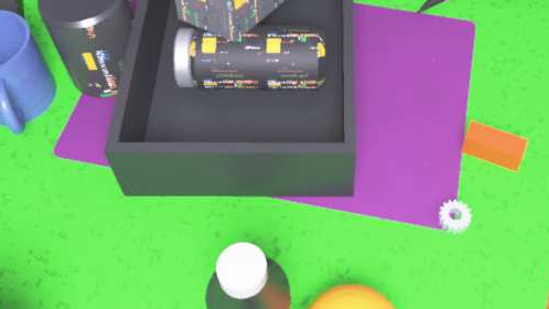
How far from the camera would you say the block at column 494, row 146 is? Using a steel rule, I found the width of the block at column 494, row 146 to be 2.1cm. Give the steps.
Physical size = 2.1 cm (given)
Opposite edges: (489, 161), (499, 130)
Size in pixels = √((499 - 489)² + (161 - 130)²) = 33 px
Focal length ≈ 730 px
Distance from the camera = focal length · physical size / size in pixels = 730 · 2.1 / 33 = 46.5 cm
